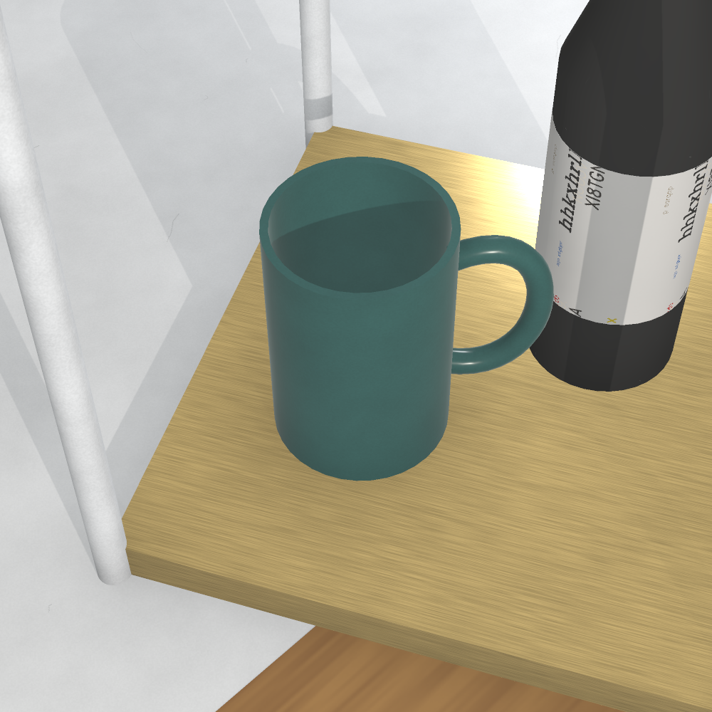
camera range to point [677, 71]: 460 mm
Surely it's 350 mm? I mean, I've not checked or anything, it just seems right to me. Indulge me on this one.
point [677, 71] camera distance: 460 mm
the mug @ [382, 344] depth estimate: 489 mm
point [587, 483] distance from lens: 547 mm
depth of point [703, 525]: 534 mm
